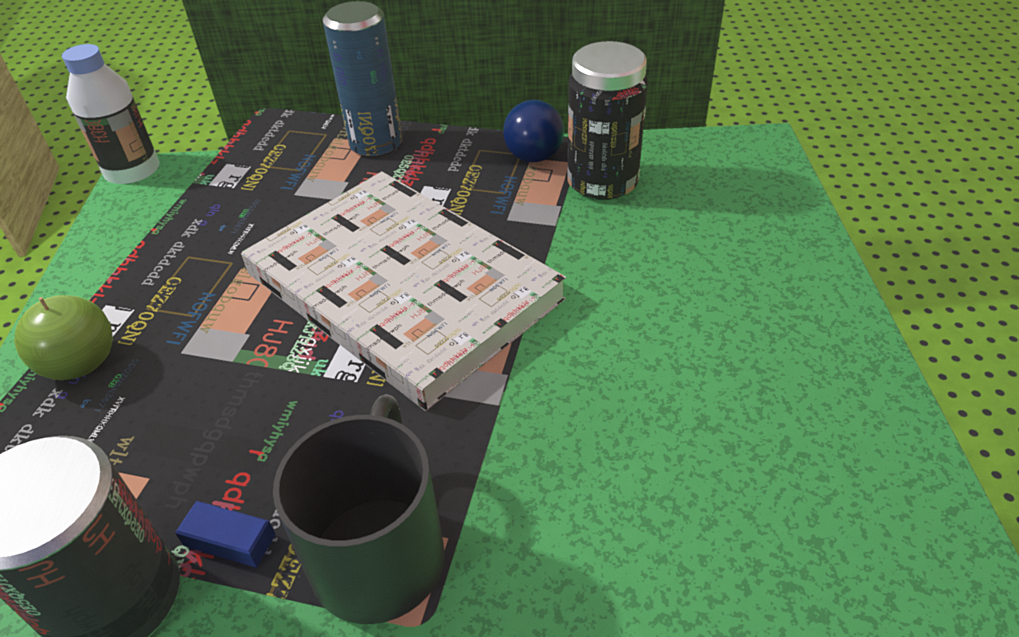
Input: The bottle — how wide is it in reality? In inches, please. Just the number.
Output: 2
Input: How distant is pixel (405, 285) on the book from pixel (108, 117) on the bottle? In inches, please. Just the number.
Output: 13.2
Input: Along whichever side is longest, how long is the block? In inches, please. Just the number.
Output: 2.1
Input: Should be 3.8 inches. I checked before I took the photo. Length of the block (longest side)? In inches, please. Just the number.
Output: 3.8
